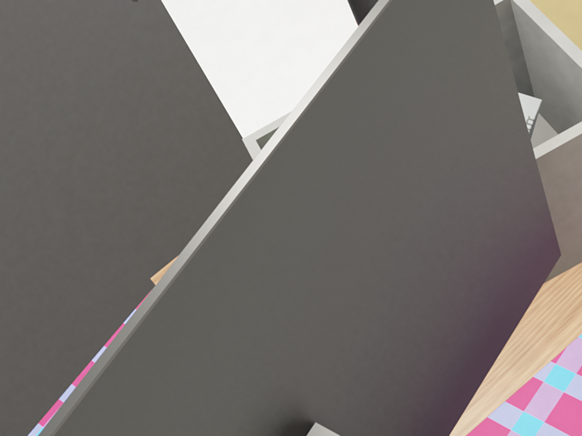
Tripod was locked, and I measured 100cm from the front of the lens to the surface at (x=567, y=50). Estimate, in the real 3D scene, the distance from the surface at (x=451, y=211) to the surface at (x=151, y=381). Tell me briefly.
The 3D distance between the surface at (x=451, y=211) and the surface at (x=151, y=381) comes to 30.5cm.
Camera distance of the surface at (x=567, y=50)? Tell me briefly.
The distance from the camera to the surface at (x=567, y=50) is 100cm.
